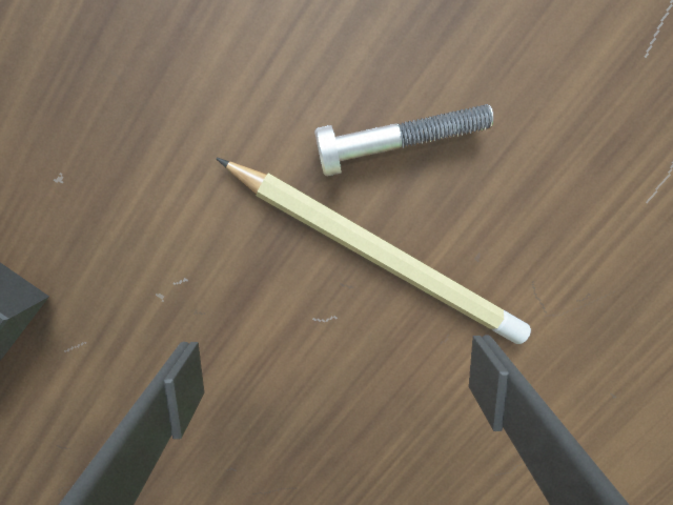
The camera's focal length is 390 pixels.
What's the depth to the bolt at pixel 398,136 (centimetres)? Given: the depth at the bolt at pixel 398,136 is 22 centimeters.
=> 22
